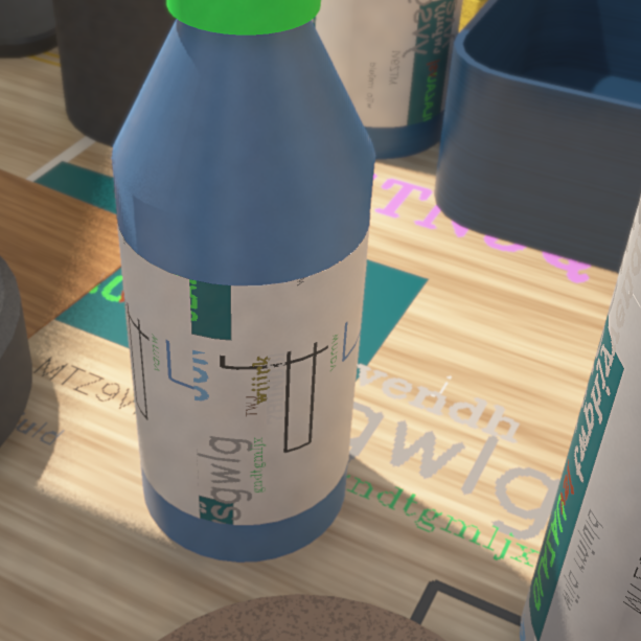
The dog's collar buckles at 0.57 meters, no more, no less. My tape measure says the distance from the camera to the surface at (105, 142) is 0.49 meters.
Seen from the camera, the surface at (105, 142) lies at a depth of 0.49 meters.
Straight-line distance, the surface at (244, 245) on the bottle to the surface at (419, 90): 0.26 meters.
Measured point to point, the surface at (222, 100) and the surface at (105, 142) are 0.28 meters apart.
